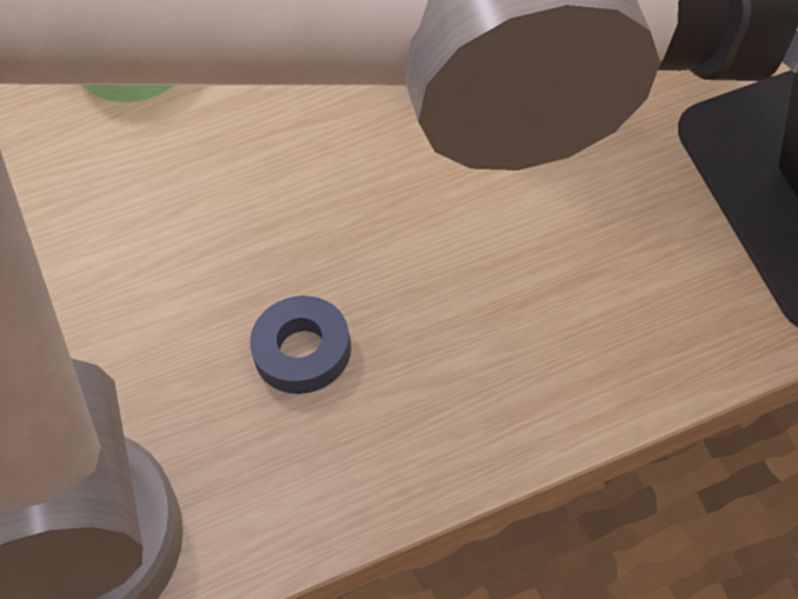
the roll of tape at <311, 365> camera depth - 118.2 centimeters
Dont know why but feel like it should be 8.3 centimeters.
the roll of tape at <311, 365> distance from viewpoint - 118.2 centimeters
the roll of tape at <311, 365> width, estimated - 6.7 centimeters
